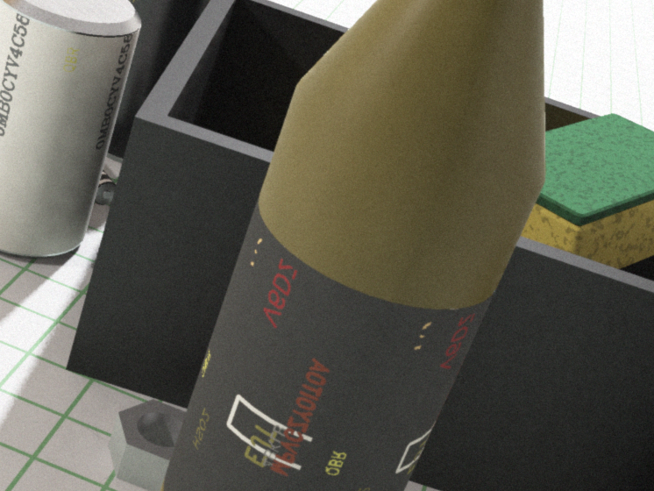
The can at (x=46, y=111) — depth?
Roughly 529 mm from the viewpoint.
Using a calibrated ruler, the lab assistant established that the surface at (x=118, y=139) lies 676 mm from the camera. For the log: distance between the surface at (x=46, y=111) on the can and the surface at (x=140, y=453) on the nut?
Straight line: 165 mm.
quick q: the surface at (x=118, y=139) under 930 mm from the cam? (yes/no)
yes
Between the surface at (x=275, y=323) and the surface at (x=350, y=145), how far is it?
59 mm
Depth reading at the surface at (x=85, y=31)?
514 mm from the camera.
